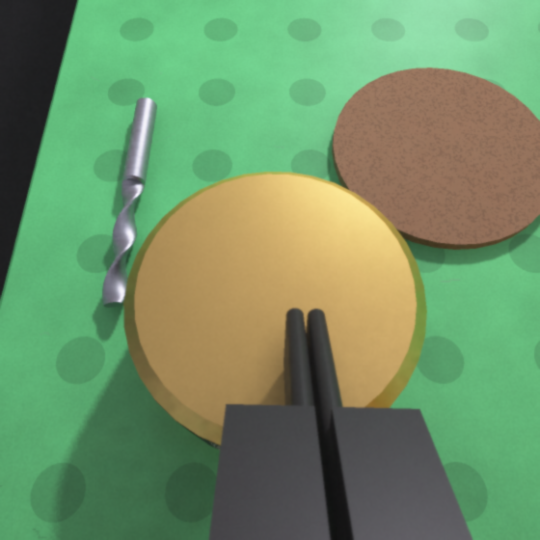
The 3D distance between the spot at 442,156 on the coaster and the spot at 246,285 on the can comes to 10.7 centimetres.
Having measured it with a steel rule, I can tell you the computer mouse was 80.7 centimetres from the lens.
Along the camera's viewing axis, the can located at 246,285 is 13.1 centimetres out.
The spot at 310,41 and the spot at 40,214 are 14.3 centimetres apart.
